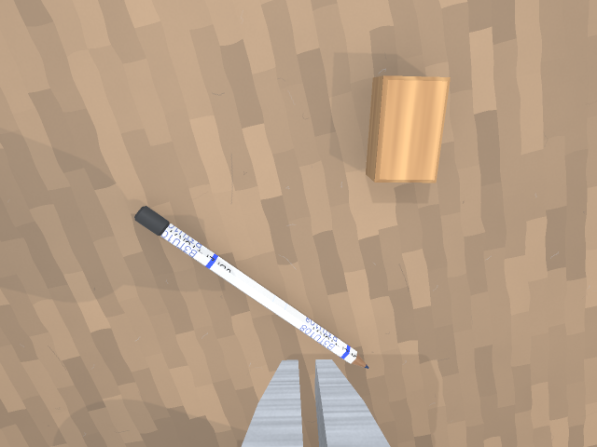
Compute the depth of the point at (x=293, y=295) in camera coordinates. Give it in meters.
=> 0.18 m
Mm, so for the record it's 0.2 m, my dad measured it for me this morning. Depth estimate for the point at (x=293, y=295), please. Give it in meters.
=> 0.2 m
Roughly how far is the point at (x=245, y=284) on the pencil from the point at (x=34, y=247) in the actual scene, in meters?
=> 0.1 m
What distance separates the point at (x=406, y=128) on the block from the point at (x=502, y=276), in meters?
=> 0.1 m
